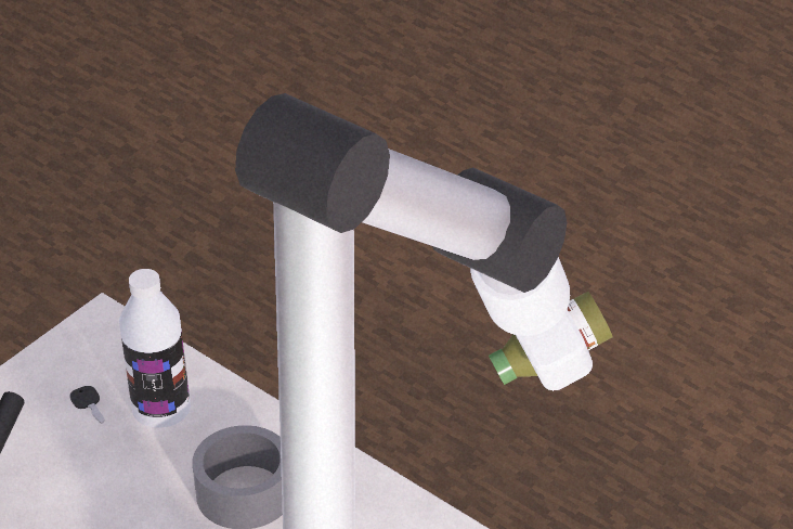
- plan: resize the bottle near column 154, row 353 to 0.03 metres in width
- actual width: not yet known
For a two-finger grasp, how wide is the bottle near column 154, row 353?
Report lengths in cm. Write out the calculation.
Distance from the camera ≈ 267.5 cm
Endpoints: (124, 352), (182, 344)
Size in pixels = √((182 - 124)² + (352 - 344)²) = 59 px
Focal length ≈ 2680 px
Actual size = distance from the camera × size in pixels / focal length = 267.5 × 59 / 2680 = 5.9 cm
